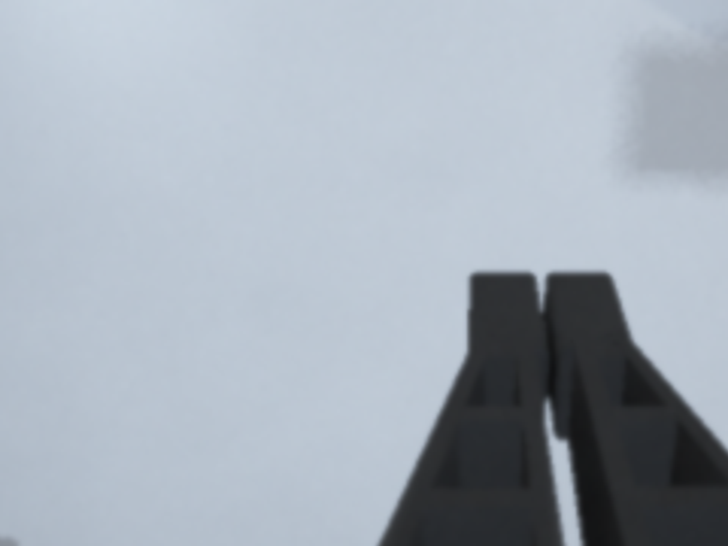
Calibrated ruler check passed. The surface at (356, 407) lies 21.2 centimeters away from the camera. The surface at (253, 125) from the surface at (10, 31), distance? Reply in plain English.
5 centimeters
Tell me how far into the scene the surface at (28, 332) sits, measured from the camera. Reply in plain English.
That's 21.1 centimeters.
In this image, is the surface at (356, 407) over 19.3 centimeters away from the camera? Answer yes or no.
Yes.
